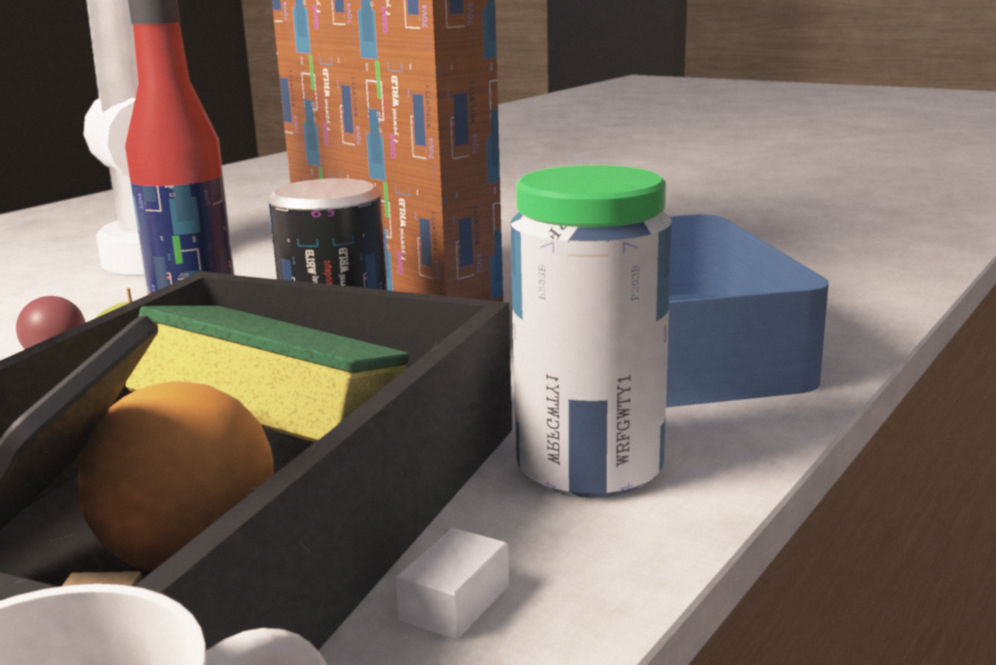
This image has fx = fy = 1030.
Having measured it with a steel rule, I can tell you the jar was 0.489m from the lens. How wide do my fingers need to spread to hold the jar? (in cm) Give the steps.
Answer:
Distance ≈ 48.9 cm (your figure)
Edges: (513, 331), (668, 331)
Span in the image = 668 - 513 = 155 px
True span = distance * span in the image / focal length = 48.9 * 155 / 1030 = 7.4 cm
